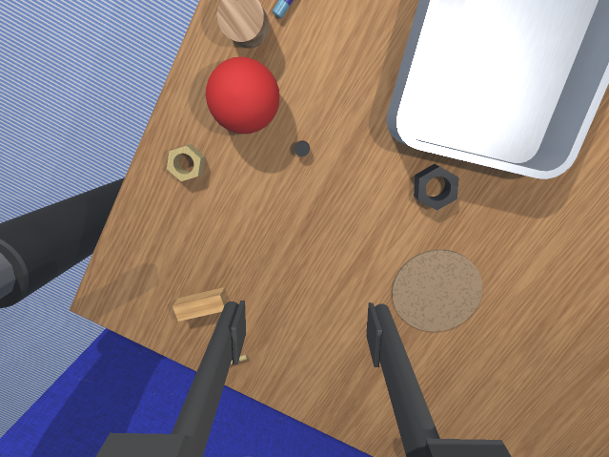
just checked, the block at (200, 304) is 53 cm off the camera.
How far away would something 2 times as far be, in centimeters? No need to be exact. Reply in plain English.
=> It works out to 106 cm.
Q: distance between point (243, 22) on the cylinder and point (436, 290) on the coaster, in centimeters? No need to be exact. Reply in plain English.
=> The segment joining point (243, 22) on the cylinder and point (436, 290) on the coaster has a length of 40 cm.
